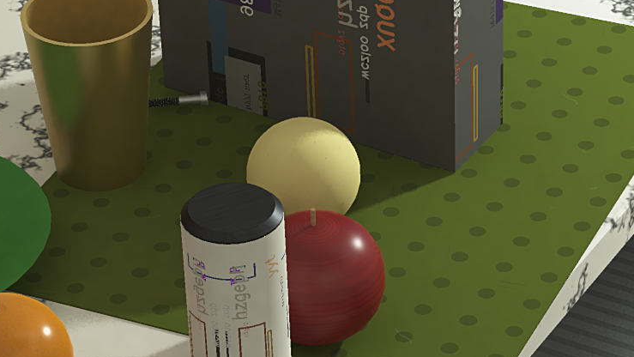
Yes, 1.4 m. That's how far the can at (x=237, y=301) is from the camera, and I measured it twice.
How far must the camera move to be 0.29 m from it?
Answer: 1.11 m
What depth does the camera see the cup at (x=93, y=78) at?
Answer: about 1.6 m
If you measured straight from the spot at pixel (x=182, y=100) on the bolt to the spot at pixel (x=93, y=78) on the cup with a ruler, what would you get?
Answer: about 0.13 m
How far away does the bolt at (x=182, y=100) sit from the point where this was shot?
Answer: about 1.72 m
